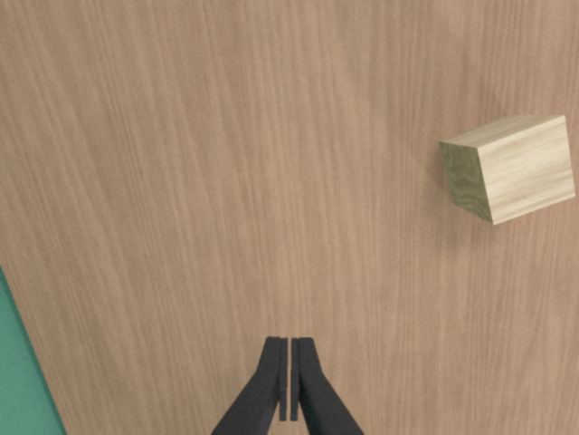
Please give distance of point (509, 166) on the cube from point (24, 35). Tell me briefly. About 20.6 cm.
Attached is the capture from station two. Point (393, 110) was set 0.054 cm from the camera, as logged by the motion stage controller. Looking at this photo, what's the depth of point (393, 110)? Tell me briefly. That 0.054 cm doesn't fit this picture. I'd estimate 15.5 cm.
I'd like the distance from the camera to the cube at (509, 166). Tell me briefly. It's 13 cm away.
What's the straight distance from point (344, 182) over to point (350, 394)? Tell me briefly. 12.9 cm or so.
